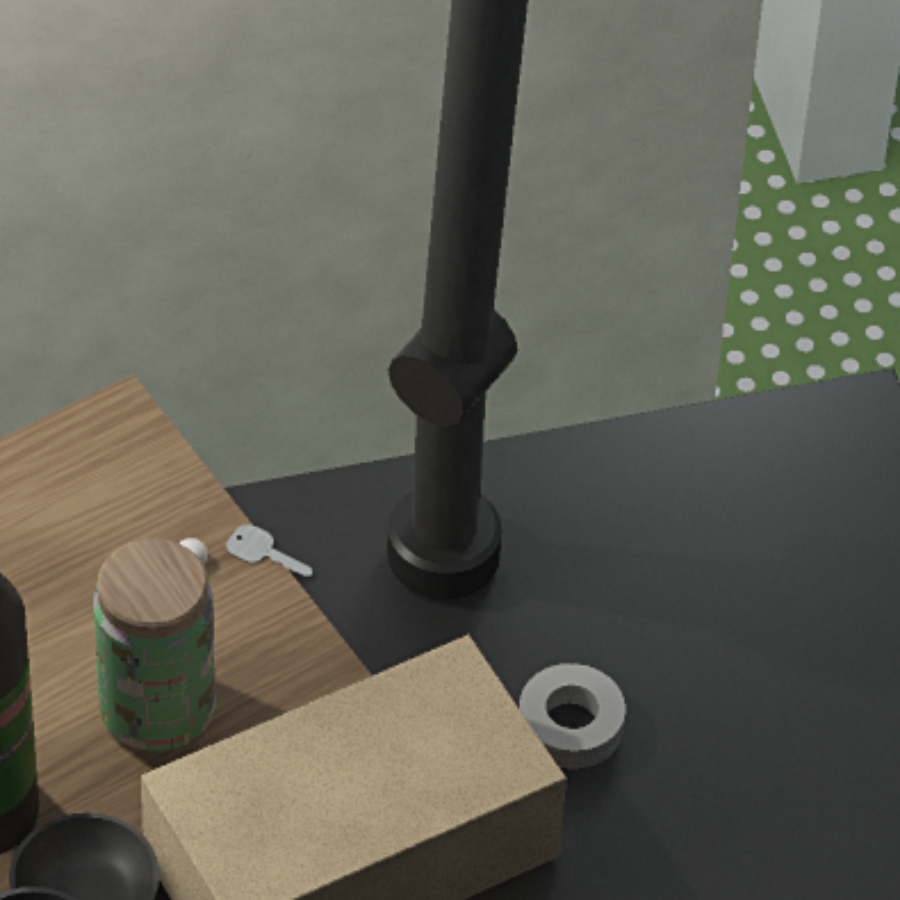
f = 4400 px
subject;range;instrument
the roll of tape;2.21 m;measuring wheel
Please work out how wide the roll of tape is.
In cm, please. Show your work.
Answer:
Distance ≈ 221.0 cm (as stated)
Opposite edges: (541, 737), (616, 685)
Size in the image = √((616 − 541)² + (737 − 685)²) = 91 px
Real size = distance × size in the image / focal length = 221.0 × 91 / 4400 = 4.6 cm
